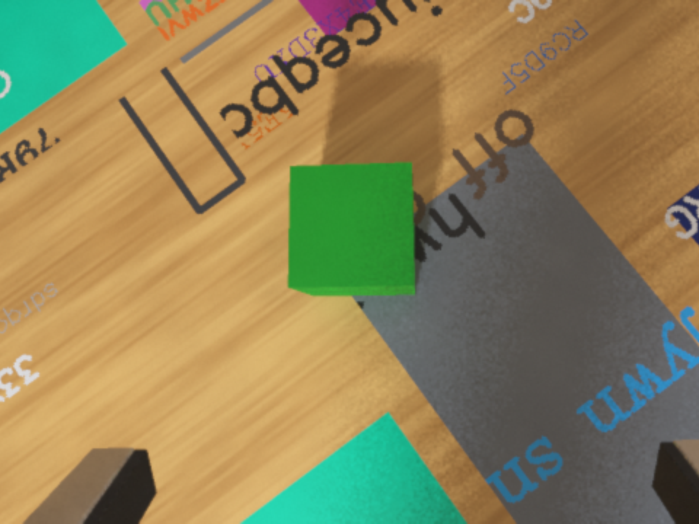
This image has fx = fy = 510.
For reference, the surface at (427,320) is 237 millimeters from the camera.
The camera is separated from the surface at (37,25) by 287 millimeters.
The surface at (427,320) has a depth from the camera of 237 millimeters.
